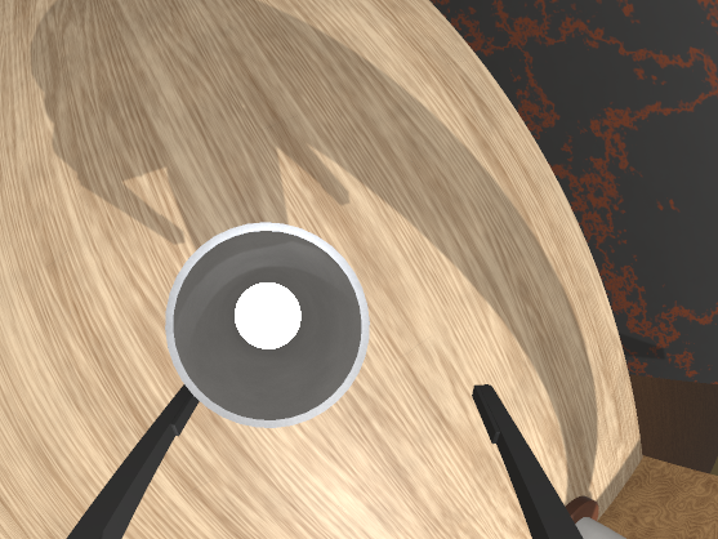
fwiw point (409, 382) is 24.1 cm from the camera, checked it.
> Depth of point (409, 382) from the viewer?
24.1 cm.
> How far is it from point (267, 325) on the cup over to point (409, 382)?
11.3 cm.
